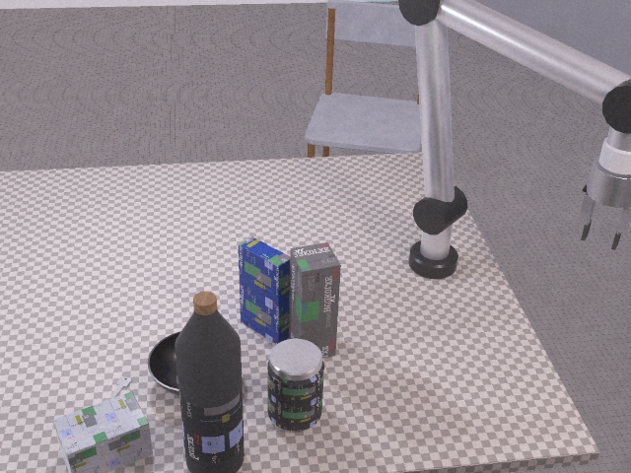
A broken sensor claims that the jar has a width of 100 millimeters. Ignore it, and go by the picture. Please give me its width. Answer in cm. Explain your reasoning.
Distance ≈ 121.8 cm
Opposite edges: (267, 385), (322, 385)
Apparent size = 322 − 267 = 55 px
Focal length ≈ 800 px
Actual size = distance × apparent size / focal length = 121.8 × 55 / 800 = 8.4 cm
